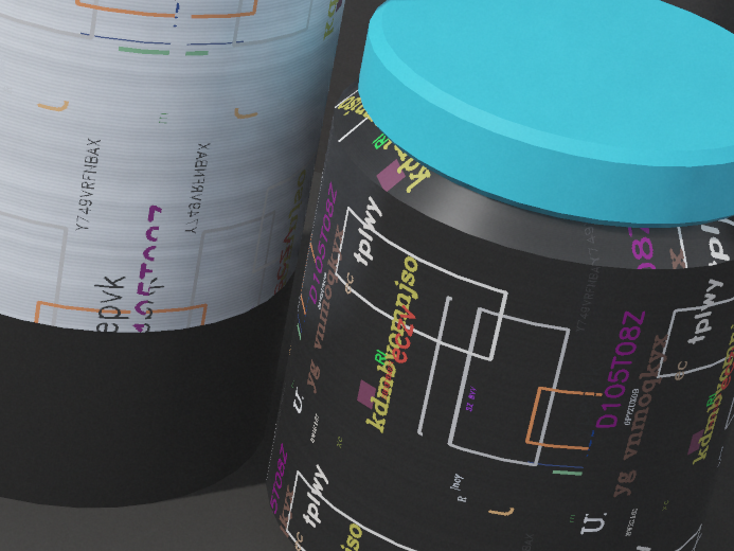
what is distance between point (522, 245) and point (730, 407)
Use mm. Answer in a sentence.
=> They're about 64mm apart.
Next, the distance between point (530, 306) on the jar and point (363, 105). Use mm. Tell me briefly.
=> Straight line: 50mm.
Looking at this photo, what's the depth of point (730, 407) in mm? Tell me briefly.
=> Looks like 467mm.
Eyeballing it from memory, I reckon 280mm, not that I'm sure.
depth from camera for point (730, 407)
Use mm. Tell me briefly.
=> Roughly 467mm.
